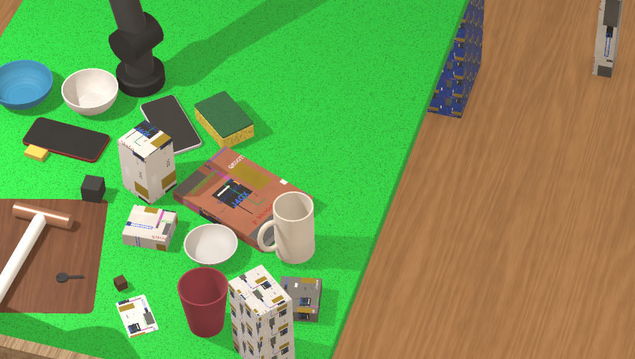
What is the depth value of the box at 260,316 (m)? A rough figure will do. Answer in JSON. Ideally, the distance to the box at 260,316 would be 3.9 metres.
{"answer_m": 3.2}
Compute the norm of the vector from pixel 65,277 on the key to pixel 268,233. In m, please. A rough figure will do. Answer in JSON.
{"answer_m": 0.4}
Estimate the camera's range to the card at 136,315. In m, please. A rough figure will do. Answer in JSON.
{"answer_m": 3.5}
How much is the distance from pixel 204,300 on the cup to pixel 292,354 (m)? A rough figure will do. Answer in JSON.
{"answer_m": 0.2}
